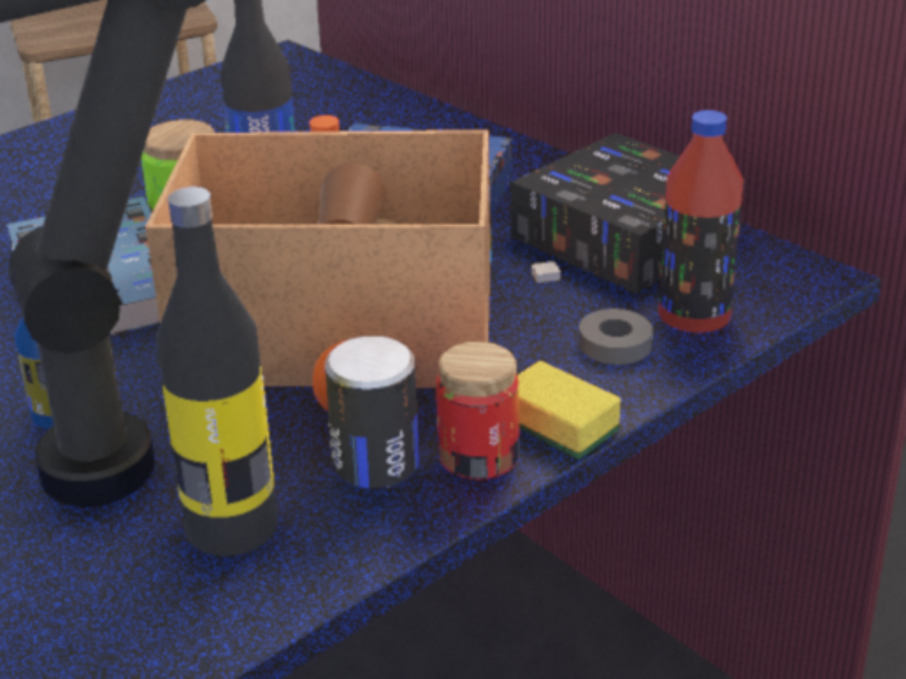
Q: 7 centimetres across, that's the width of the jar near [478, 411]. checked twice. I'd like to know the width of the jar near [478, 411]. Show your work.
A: Physical span = 7.0 cm (your figure)
Answer: 7.0 cm
